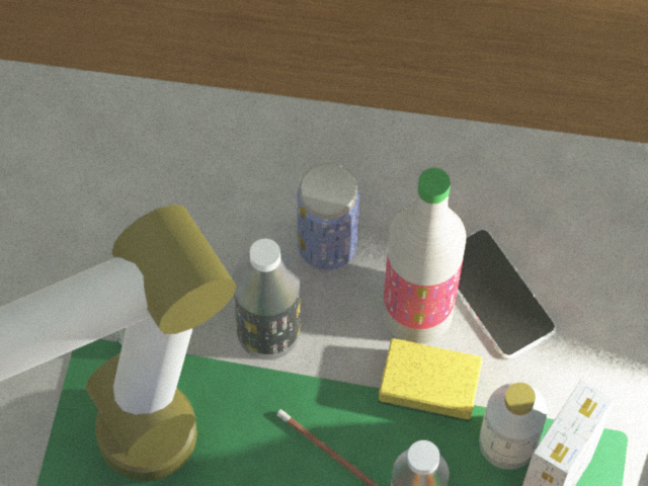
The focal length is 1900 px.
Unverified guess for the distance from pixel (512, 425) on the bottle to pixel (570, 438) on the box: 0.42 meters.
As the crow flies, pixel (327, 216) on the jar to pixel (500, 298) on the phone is 0.23 meters.
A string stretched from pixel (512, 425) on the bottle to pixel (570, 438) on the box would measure 0.1 meters.
